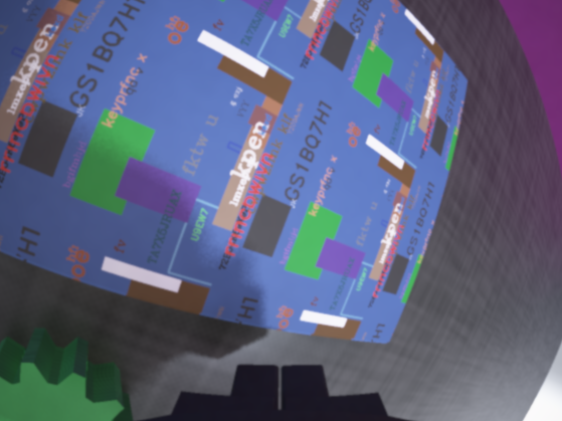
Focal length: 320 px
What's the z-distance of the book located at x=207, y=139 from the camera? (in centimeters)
8

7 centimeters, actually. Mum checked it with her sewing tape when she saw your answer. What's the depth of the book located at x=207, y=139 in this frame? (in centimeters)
7

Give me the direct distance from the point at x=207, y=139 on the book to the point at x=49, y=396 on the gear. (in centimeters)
7.2

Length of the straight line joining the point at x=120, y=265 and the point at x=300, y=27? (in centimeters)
7.6

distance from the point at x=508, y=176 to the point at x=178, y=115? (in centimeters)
20.2

